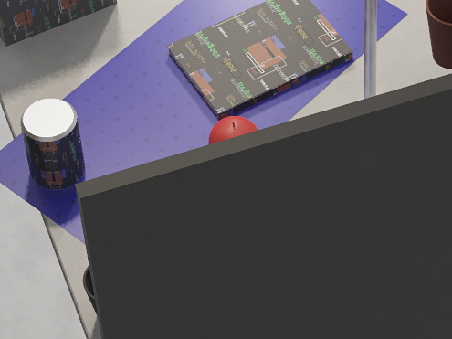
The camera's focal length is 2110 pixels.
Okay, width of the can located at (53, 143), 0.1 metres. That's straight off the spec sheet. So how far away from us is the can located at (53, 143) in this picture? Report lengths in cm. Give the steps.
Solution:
True size ~ 10.0 cm (from the question)
Edge pixels: (25, 148), (79, 139)
Size in pixels = sqrt((79 - 25)**2 + (148 - 139)**2) = 55 px
Depth = focal length * true size / size in pixels = 2110 * 10.0 / 55 = 383.6 cm
